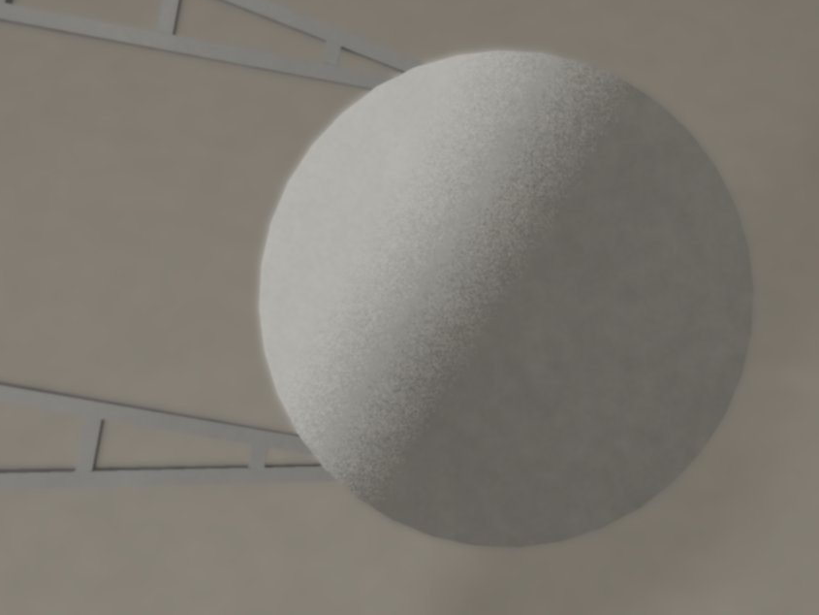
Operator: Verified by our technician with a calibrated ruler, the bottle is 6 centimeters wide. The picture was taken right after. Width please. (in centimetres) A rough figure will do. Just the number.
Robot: 6
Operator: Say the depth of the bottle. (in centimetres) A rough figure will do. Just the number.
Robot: 23
